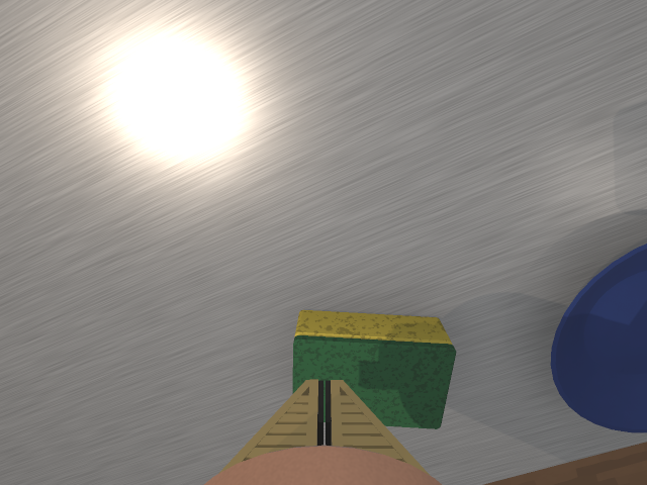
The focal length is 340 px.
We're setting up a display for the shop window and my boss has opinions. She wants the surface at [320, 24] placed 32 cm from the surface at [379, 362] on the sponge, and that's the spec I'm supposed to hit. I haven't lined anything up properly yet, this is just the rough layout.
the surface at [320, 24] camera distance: 17.5 cm.
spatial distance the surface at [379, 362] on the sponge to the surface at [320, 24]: 18.6 cm.
